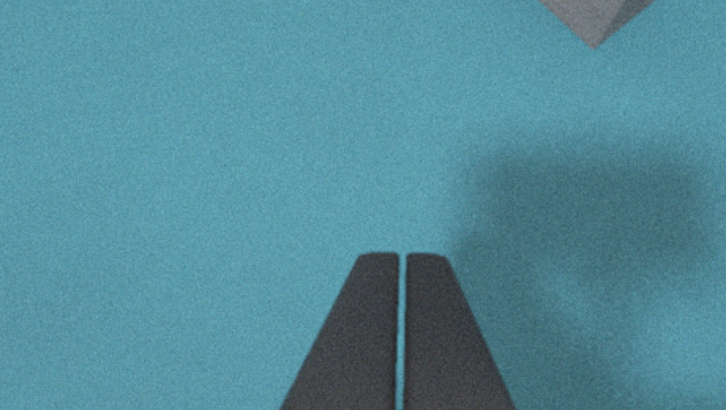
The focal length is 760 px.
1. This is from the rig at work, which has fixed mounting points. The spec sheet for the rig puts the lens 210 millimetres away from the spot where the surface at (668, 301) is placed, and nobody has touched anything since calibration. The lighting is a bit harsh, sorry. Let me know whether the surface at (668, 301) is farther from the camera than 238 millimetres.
No.
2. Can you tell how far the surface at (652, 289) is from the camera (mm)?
Approximately 211 millimetres.
